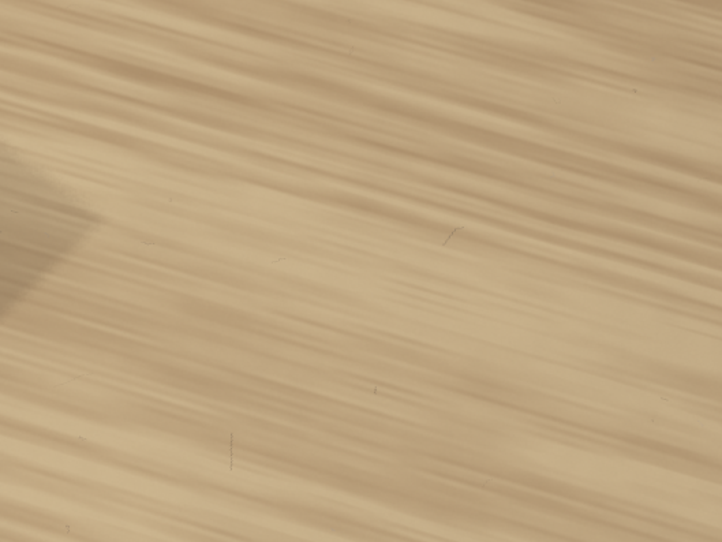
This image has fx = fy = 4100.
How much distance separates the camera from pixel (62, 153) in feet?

4.3

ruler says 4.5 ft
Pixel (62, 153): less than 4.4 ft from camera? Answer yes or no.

no

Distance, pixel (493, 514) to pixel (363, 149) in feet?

0.5

